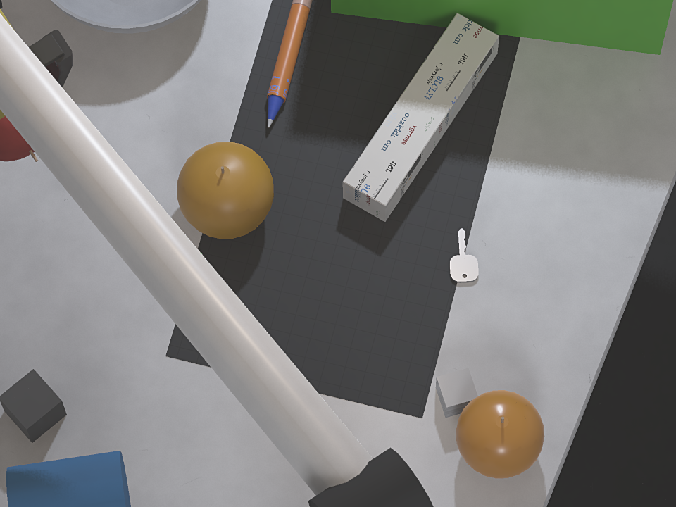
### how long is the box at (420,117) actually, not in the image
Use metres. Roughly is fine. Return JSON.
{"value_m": 0.2}

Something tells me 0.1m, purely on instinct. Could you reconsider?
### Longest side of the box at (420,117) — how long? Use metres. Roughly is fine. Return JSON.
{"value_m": 0.2}

